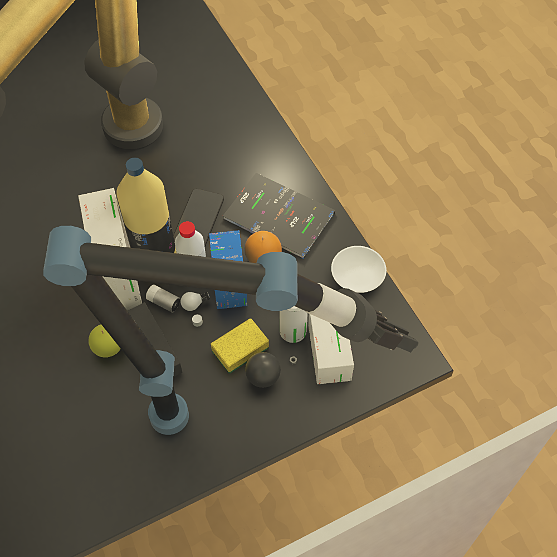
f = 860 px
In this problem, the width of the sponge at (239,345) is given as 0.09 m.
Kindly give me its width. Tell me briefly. 0.09 m wide.
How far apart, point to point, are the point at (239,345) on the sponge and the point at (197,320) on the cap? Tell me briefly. Straight line: 0.15 m.
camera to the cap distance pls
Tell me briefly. Depth: 2.32 m.
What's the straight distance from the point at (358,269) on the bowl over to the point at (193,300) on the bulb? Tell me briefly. 0.47 m
